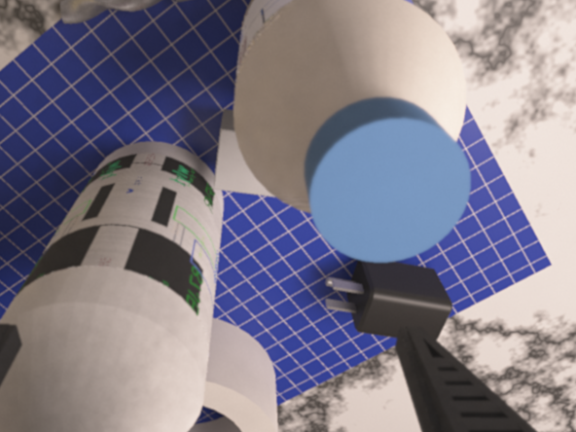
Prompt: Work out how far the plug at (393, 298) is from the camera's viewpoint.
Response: ~259 mm

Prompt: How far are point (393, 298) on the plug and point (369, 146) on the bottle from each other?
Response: ~178 mm

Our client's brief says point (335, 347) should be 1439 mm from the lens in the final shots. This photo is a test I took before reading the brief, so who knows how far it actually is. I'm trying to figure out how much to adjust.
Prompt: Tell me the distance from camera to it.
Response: ~319 mm

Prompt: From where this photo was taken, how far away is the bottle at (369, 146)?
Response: ~93 mm

